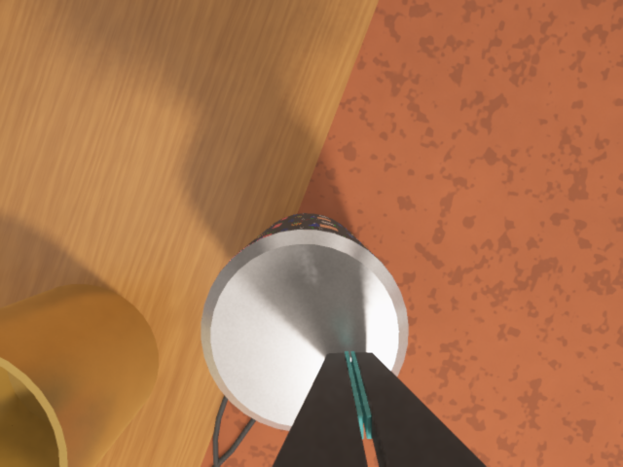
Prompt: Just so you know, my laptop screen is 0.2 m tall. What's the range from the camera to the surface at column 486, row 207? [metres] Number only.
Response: 0.256

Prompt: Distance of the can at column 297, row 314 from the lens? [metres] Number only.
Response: 0.137

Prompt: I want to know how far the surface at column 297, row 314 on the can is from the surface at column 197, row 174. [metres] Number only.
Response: 0.144

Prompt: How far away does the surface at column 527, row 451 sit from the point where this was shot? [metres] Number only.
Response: 0.27

